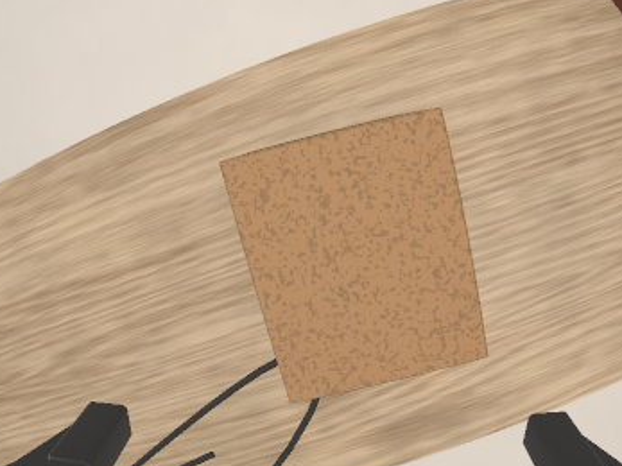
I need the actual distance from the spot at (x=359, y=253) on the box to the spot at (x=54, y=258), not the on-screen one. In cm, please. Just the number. 17
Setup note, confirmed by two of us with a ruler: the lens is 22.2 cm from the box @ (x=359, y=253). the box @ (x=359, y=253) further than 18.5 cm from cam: yes
